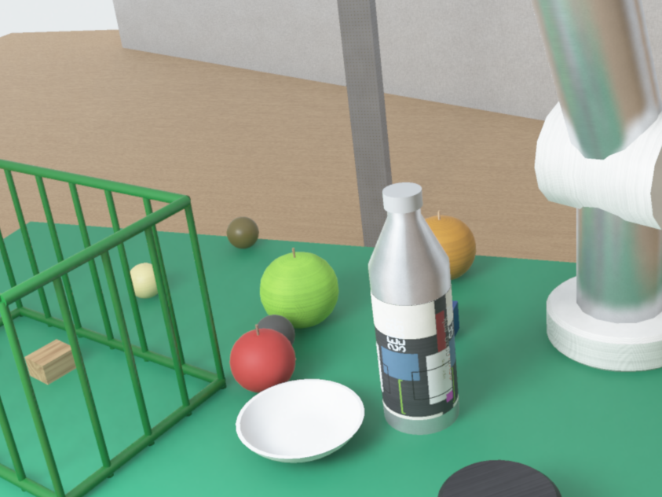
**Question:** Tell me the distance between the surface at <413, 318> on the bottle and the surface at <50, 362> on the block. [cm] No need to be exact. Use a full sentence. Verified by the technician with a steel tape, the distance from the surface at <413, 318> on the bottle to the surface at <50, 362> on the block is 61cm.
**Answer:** The 3D distance between the surface at <413, 318> on the bottle and the surface at <50, 362> on the block comes to 61cm.

